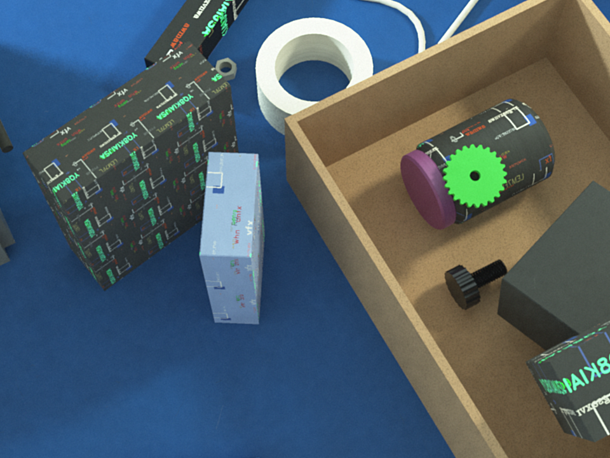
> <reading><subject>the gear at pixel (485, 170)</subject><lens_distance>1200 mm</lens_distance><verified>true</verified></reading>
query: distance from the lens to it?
1200 mm
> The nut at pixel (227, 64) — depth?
1377 mm
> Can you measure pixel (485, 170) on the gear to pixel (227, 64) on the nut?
367 mm
